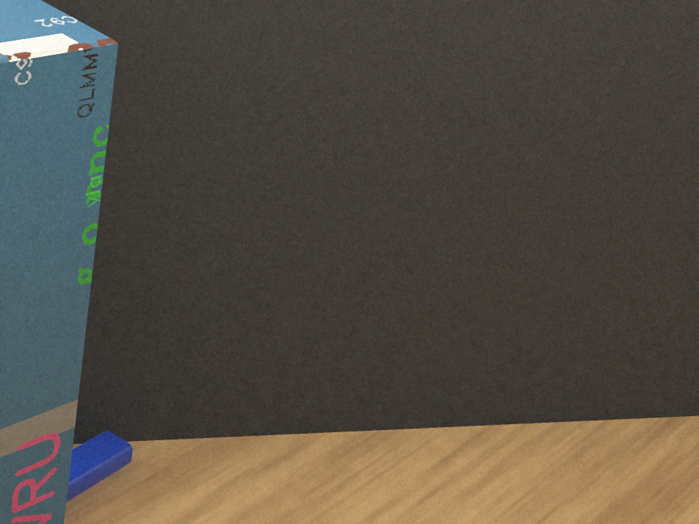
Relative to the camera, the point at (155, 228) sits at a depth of 44.6 cm.
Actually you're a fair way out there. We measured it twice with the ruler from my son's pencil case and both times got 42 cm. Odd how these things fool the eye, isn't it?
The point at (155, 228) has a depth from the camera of 42 cm.
